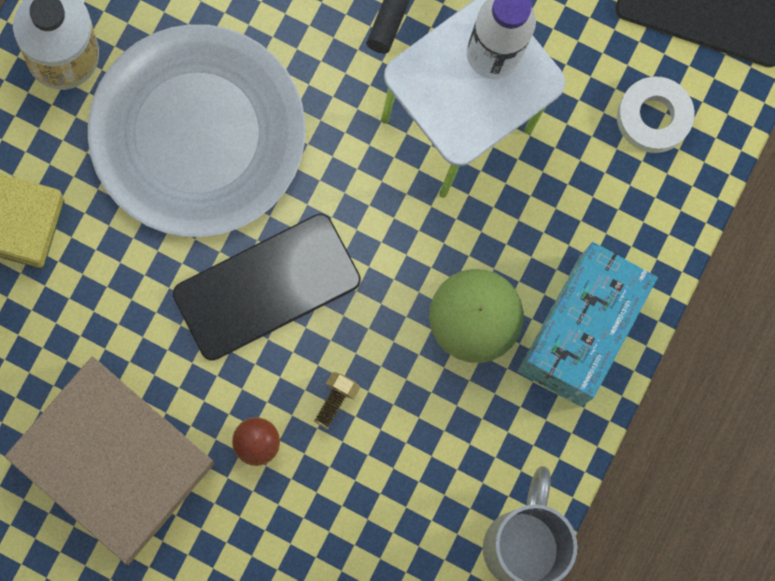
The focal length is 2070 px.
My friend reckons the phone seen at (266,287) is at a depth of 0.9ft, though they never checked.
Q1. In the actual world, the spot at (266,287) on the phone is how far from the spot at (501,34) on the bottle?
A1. 1.2ft

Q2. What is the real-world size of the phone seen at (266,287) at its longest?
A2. 0.5ft

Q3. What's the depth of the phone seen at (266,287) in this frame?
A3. 6.2ft

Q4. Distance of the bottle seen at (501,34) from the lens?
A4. 5.4ft

